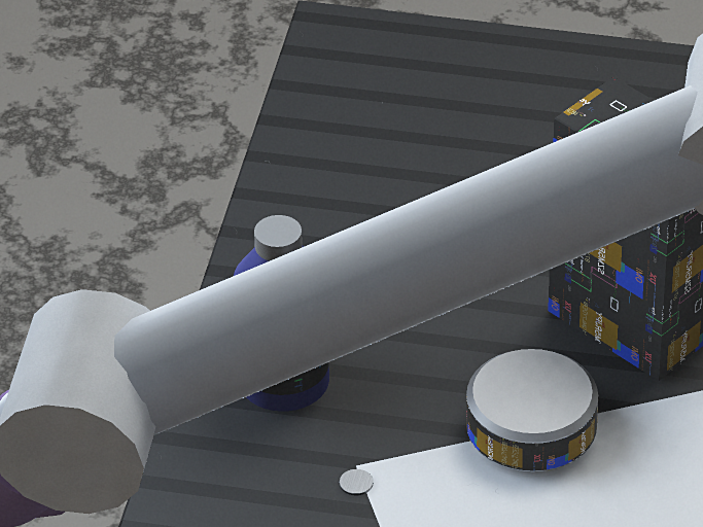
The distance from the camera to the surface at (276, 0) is 4 metres.
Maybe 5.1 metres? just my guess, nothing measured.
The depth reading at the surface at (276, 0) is 4 metres.
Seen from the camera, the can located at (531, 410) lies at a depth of 2.2 metres.
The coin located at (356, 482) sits 2.2 metres from the camera.
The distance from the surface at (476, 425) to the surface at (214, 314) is 0.8 metres.
